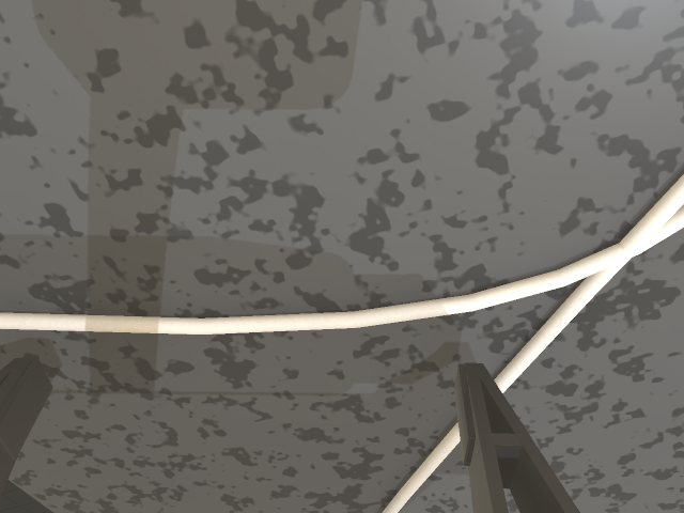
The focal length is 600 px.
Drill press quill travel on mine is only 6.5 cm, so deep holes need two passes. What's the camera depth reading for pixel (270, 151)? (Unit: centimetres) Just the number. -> 11.1
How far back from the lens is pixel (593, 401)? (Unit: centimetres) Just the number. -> 15.4
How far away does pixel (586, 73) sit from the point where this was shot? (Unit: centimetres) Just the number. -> 9.9
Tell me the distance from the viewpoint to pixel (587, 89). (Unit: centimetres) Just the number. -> 10.1
